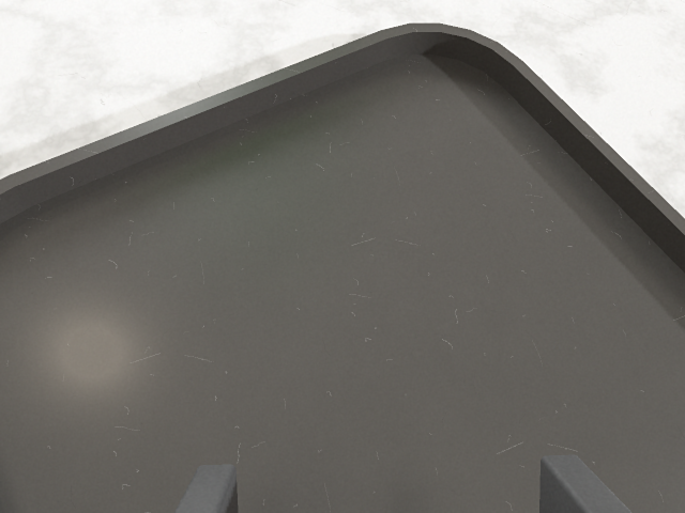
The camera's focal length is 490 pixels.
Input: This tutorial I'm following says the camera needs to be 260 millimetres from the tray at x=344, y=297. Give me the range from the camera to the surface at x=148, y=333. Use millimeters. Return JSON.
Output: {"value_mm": 190}
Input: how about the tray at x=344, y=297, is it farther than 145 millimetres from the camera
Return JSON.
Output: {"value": true}
